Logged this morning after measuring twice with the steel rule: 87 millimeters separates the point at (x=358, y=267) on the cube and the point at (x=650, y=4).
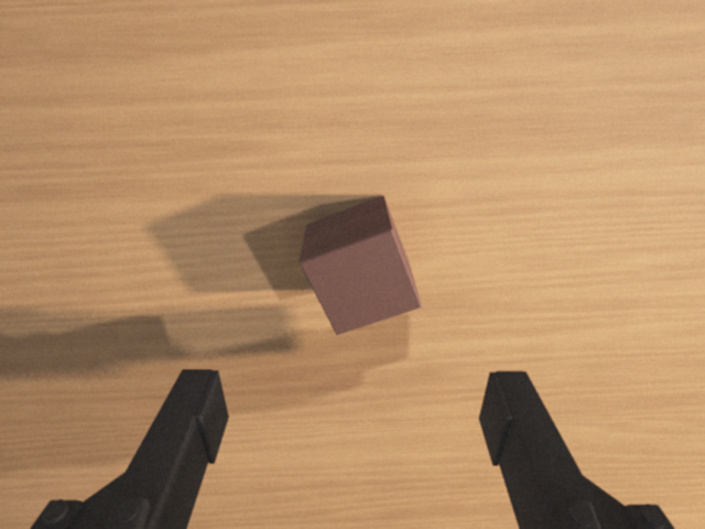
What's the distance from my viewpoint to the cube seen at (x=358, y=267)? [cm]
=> 9.8 centimetres
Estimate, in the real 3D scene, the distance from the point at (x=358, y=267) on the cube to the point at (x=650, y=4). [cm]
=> 8.7 centimetres
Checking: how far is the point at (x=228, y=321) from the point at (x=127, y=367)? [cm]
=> 4.1 centimetres
